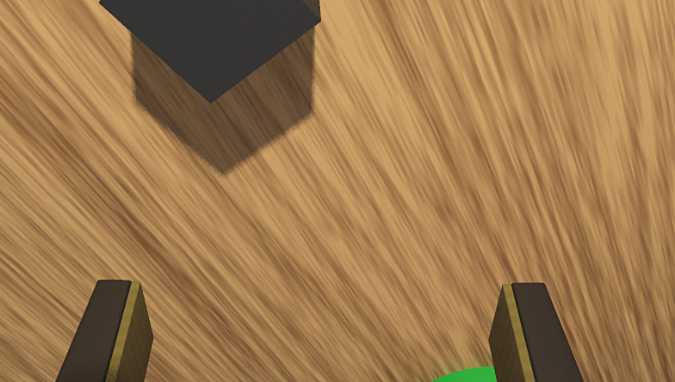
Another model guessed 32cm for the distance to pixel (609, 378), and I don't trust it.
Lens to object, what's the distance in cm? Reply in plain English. The depth is 42.5cm.
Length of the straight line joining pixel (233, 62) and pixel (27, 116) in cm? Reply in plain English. I get 10.9cm.
